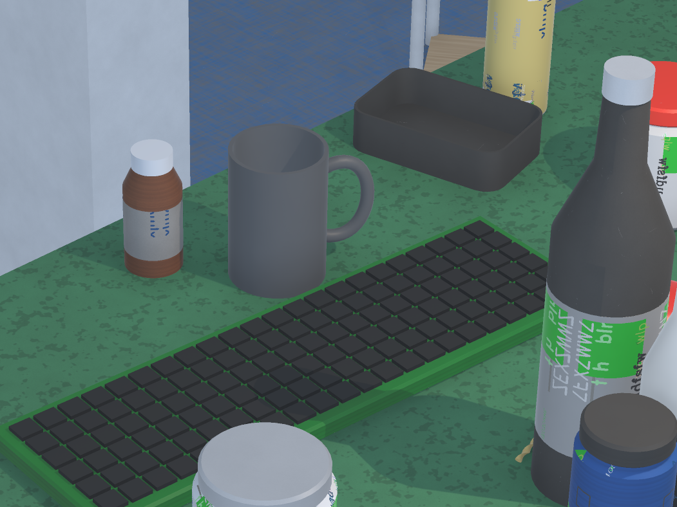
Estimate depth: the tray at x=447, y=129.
198 cm

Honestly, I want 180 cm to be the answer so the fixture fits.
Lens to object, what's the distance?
198 cm

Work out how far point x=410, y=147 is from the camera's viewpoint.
192 cm

